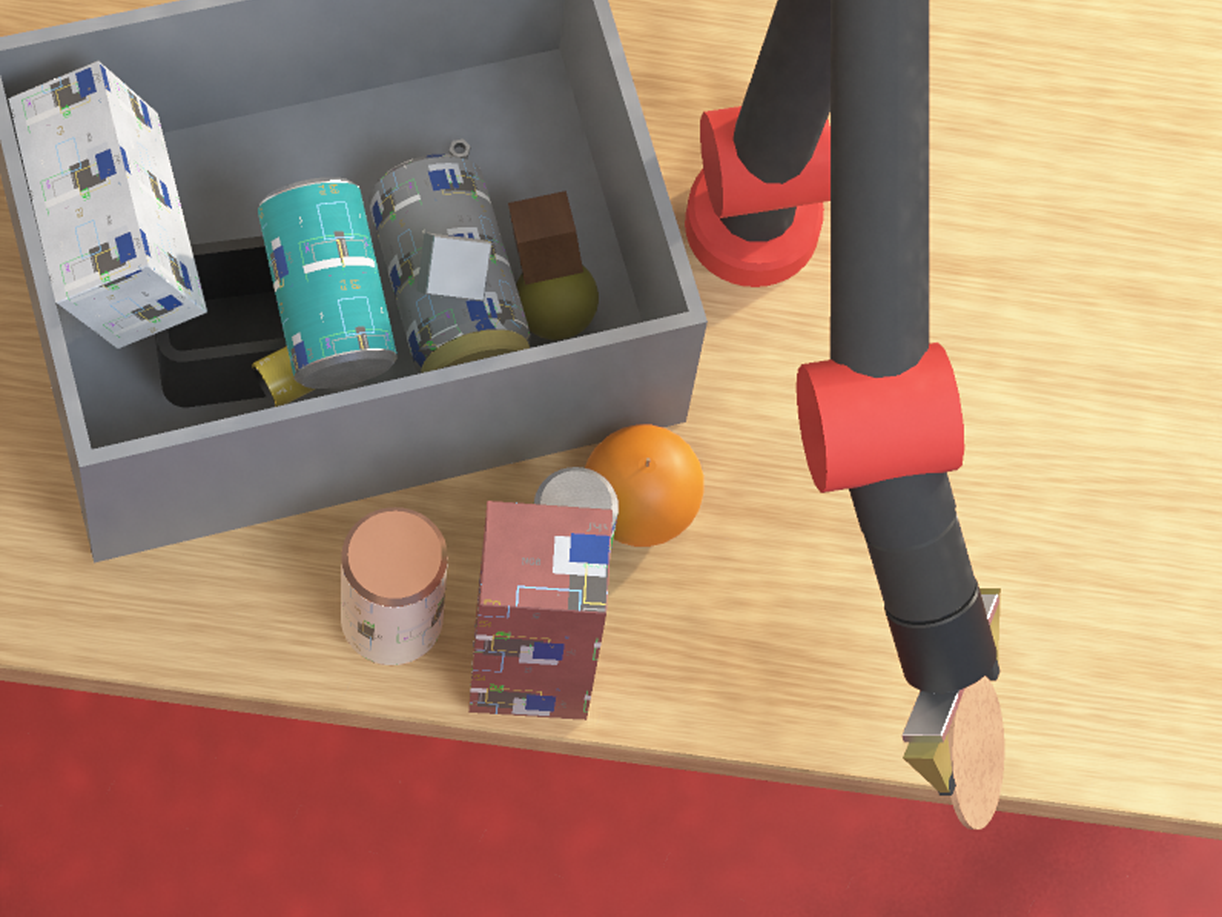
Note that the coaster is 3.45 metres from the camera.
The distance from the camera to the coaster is 3.45 metres.
